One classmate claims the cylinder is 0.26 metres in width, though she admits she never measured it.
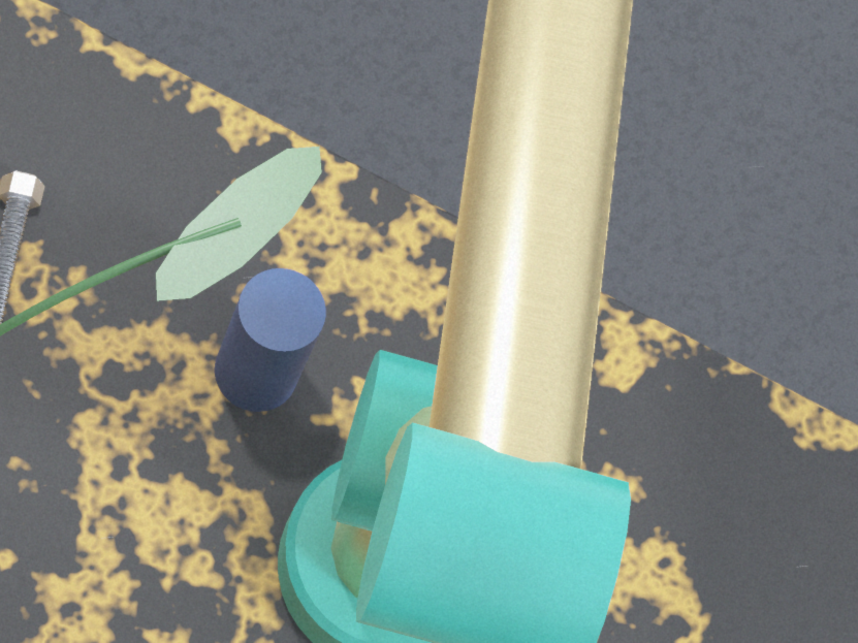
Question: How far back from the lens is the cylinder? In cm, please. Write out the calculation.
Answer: Real size ≈ 4.0 cm
Edge pixels: (229, 323), (308, 356)
Size in the image = √((308 − 229)² + (356 − 323)²) = 86 px
Focal length ≈ 3850 px
Distance from the camera = focal length × real size ÷ size in the image = 3850 × 4.0 ÷ 86 = 179.1 cm
